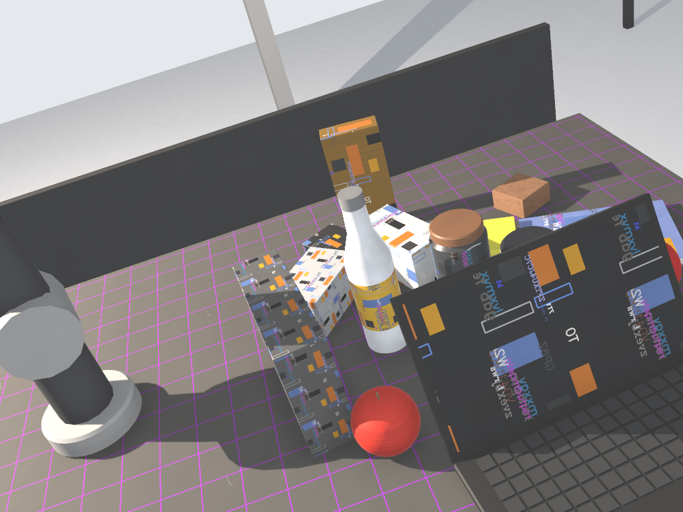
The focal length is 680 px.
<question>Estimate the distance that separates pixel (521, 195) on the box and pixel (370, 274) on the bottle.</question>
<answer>about 14.1in</answer>
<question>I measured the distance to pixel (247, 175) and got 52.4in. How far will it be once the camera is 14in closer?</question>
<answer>38.4in</answer>
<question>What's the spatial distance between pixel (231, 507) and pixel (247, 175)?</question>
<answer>about 28.7in</answer>
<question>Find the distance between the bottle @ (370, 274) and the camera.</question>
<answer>about 32.1in</answer>
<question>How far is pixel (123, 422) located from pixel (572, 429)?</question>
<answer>about 21.8in</answer>
